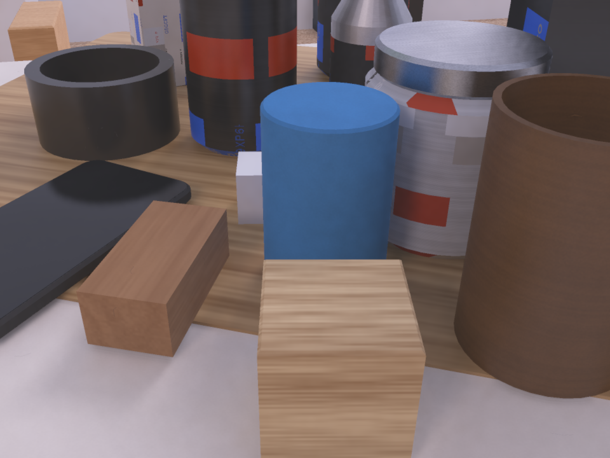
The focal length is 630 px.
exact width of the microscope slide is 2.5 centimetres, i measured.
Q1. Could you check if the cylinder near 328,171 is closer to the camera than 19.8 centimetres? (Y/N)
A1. N

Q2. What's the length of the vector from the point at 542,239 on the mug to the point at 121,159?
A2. 28.2 centimetres

